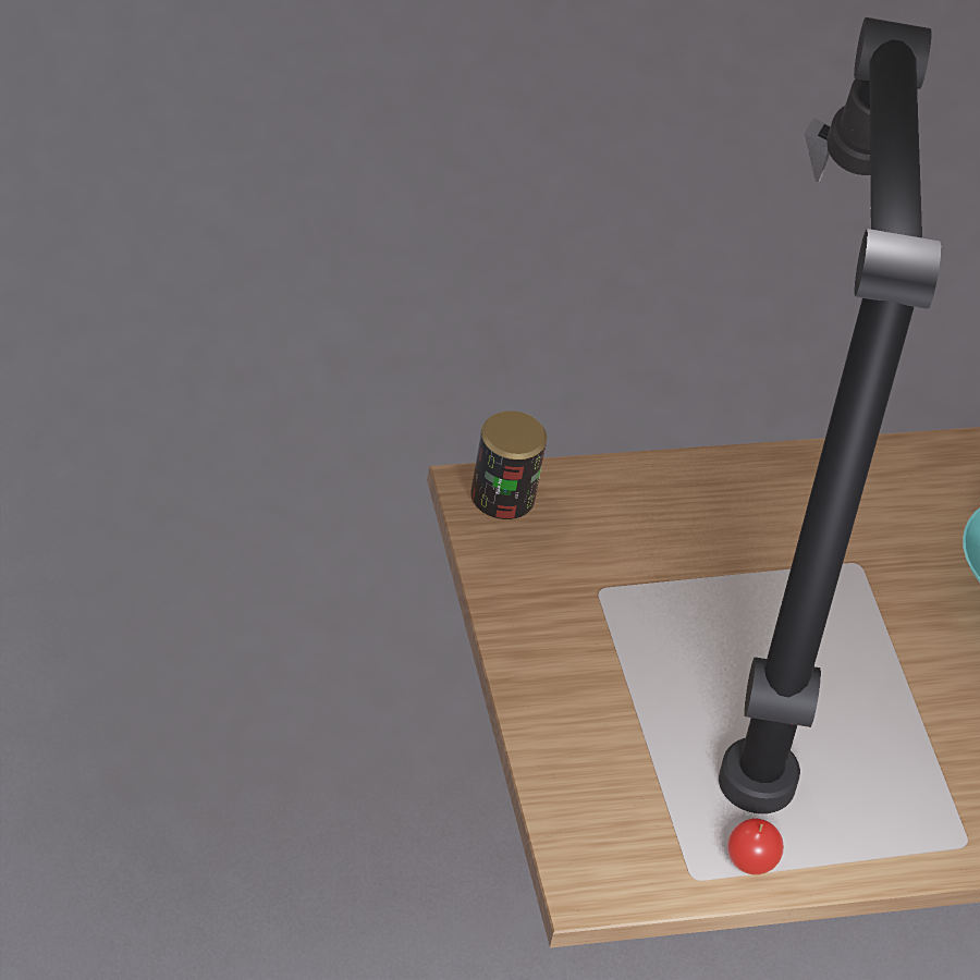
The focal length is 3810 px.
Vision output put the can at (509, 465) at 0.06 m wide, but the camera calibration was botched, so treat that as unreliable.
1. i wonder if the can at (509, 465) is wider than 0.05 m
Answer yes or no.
Yes.
